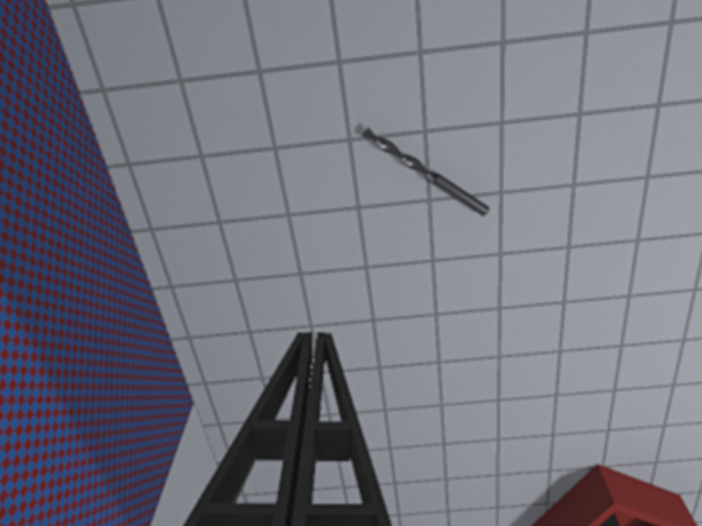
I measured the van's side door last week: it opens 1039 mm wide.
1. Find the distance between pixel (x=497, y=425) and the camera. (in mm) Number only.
475
